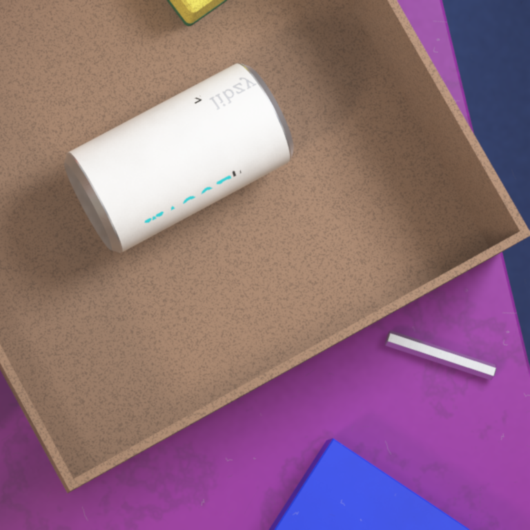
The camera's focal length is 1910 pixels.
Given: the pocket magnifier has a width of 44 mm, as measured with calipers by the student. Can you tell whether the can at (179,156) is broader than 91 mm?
No

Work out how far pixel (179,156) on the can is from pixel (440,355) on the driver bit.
203 mm

